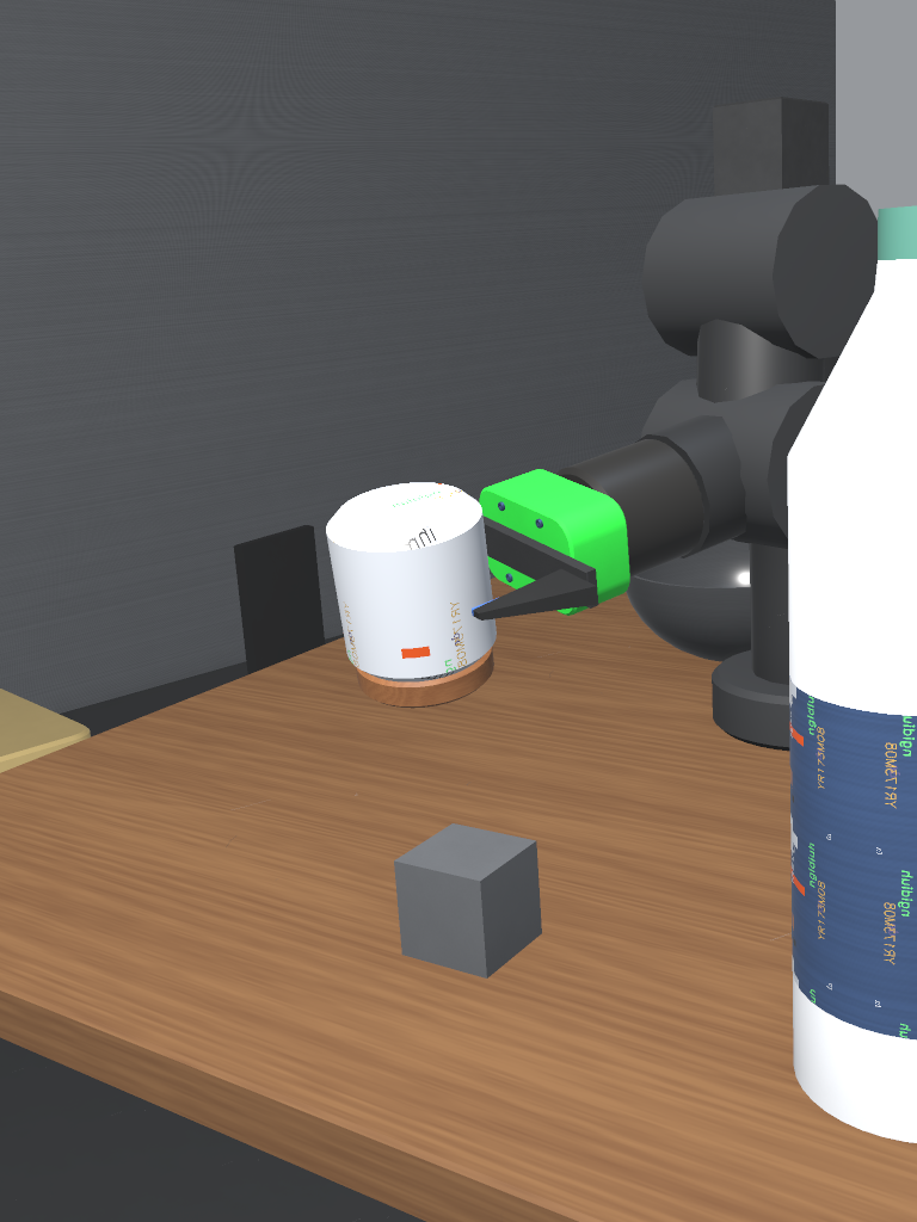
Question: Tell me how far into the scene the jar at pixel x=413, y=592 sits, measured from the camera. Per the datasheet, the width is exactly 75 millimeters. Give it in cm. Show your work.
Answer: True size ≈ 7.5 cm (your figure)
Edge pixels: (340, 607), (489, 582)
Size in the image = √((489 − 340)² + (607 − 582)²) = 151 px
Focal length ≈ 1380 px
Depth = focal length × true size ÷ size in the image = 1380 × 7.5 ÷ 151 = 68.5 cm
